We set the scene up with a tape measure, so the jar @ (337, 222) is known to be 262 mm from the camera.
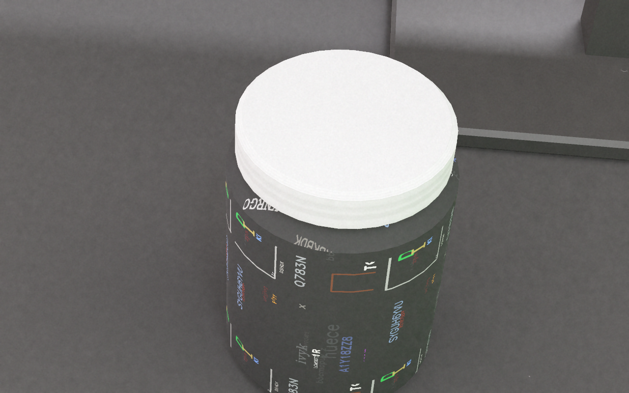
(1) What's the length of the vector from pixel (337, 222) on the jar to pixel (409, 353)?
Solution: 57 mm
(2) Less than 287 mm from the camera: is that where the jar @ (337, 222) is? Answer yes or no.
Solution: yes
